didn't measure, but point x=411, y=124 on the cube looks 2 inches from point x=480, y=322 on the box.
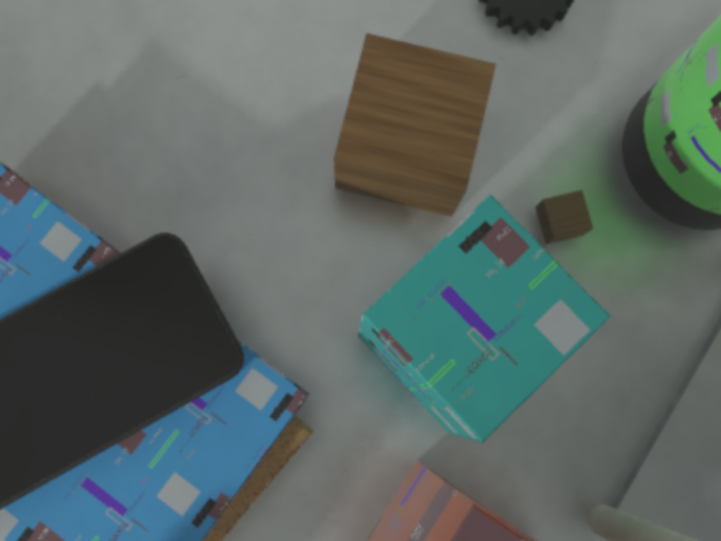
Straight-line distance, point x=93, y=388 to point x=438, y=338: 6 inches.
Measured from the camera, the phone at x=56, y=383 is 17 inches away.
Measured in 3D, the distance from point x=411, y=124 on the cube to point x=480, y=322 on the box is 5 inches.
